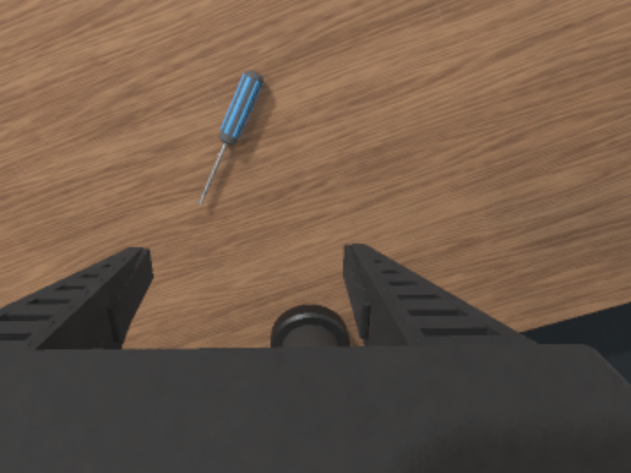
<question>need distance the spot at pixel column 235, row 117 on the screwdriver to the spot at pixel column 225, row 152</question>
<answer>44 mm</answer>
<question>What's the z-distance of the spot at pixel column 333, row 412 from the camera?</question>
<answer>48 mm</answer>
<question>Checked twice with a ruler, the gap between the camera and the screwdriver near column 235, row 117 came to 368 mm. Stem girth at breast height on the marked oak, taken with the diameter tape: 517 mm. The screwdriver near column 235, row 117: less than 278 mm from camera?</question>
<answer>no</answer>
